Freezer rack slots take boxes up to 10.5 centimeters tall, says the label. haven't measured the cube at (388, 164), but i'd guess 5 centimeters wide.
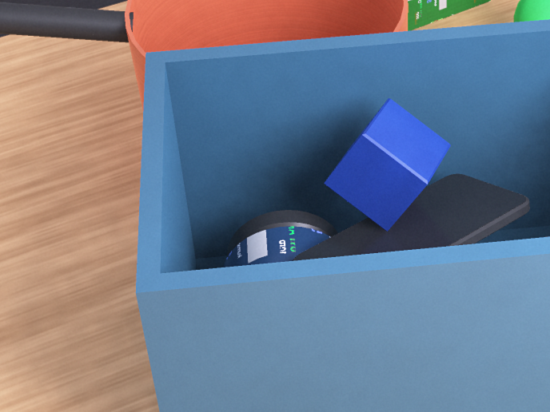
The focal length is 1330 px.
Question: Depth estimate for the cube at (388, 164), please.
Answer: 77.3 centimeters

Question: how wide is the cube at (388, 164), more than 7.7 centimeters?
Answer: nope

